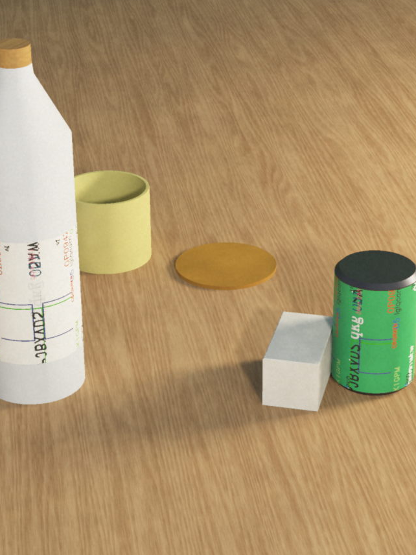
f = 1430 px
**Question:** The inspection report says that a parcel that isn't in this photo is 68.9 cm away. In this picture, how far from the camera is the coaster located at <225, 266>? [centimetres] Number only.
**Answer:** 148.1

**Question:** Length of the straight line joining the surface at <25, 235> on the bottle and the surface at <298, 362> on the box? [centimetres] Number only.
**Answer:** 25.3

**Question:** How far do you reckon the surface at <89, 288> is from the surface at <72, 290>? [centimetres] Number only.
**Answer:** 22

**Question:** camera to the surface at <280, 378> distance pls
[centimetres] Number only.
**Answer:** 122.6

